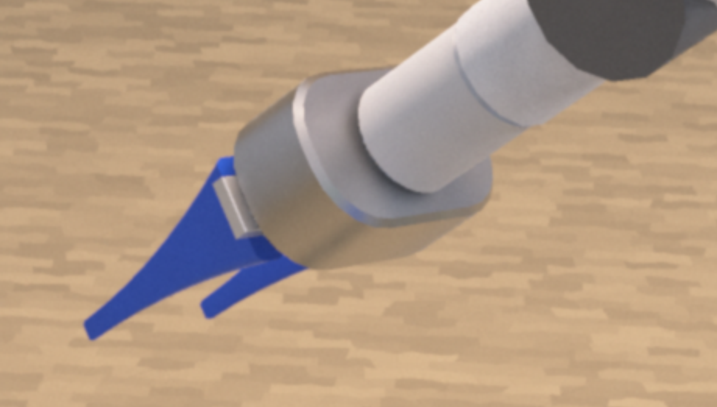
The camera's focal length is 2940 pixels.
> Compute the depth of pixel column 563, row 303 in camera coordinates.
58.9 inches.
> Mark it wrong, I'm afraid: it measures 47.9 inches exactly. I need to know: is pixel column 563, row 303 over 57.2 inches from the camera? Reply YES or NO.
NO.
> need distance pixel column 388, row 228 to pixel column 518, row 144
21.5 inches.
